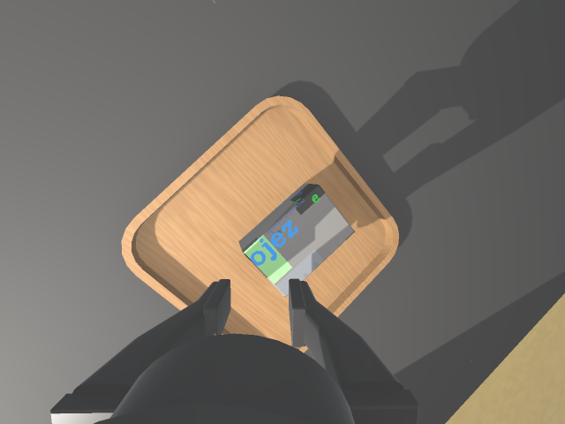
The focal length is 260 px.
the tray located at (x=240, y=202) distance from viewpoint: 6.9 inches
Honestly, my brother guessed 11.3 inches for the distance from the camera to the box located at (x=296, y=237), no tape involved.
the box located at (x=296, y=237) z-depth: 6.2 inches
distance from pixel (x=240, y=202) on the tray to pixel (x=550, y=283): 12.9 inches
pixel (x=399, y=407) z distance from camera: 2.6 inches
